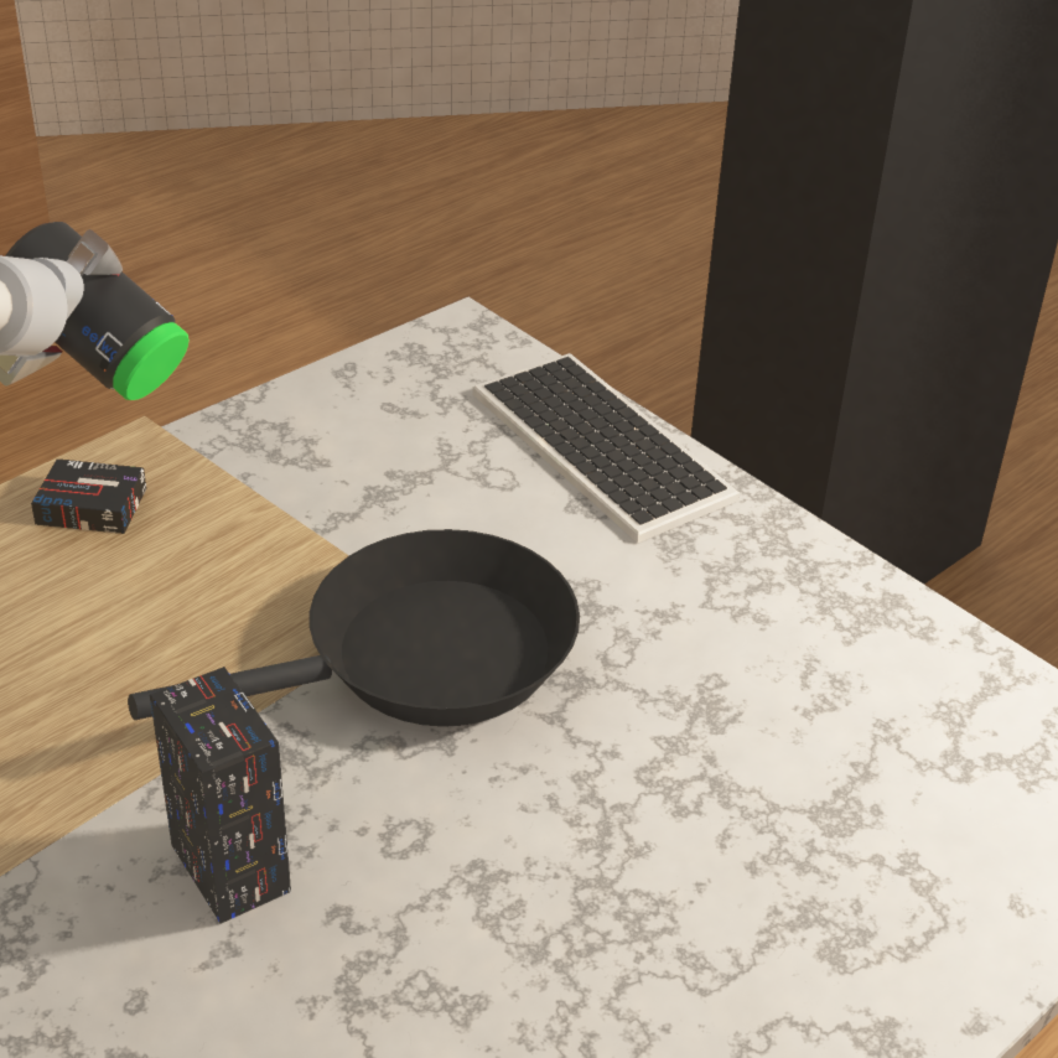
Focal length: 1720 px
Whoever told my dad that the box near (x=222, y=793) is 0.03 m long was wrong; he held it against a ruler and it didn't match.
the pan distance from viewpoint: 1.58 m.
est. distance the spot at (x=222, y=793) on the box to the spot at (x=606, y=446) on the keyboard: 0.68 m.
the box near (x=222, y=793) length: 0.19 m.
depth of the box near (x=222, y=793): 1.23 m.
